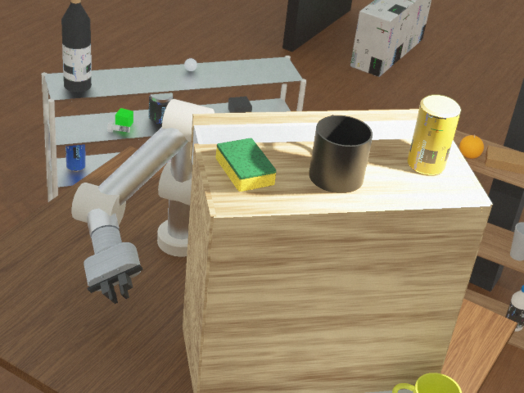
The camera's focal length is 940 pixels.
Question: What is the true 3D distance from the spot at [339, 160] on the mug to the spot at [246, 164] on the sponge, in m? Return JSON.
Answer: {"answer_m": 0.15}

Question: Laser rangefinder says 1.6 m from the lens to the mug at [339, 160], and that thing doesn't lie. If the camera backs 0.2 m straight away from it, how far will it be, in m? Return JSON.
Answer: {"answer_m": 1.8}

